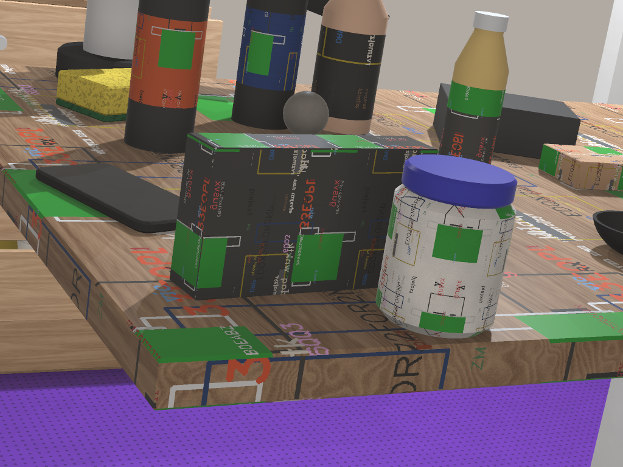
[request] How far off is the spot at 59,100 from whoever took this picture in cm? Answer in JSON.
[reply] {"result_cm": 117.4}
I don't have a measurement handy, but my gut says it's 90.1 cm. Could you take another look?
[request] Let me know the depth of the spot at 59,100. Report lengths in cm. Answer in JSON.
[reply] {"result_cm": 117.4}
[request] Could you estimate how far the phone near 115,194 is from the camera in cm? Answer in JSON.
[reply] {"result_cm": 88}
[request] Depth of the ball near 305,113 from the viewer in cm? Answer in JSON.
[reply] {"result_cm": 117.8}
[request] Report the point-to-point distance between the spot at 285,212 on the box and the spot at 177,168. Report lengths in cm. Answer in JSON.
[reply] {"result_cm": 29.7}
